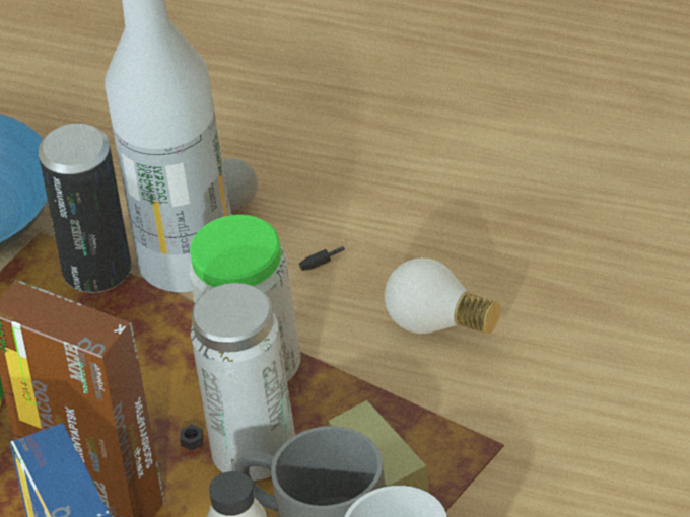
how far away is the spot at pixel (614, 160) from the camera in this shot 3.5 m.
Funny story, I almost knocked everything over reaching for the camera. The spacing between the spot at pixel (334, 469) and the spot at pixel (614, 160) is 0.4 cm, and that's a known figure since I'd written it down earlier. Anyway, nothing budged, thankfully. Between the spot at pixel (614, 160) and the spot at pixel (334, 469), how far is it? 0.4 cm can't be right. It looks like about 0.4 m.
